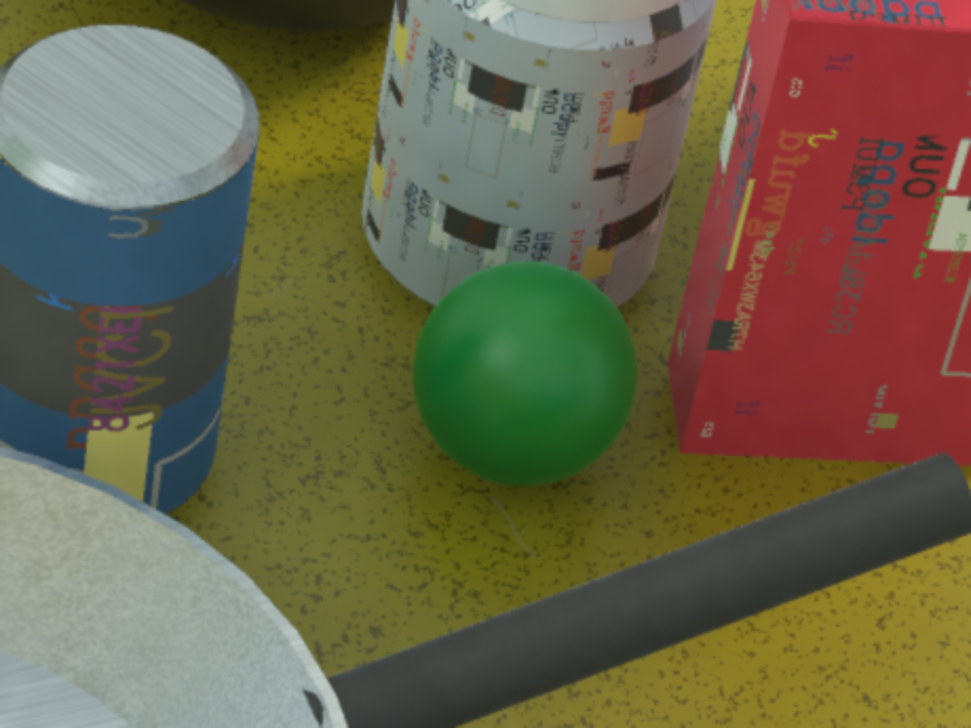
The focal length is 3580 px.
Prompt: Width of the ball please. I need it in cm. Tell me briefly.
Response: Roughly 5.9 centimetres.

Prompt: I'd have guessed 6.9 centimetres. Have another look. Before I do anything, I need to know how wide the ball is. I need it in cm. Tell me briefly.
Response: Just about 5.9 centimetres.

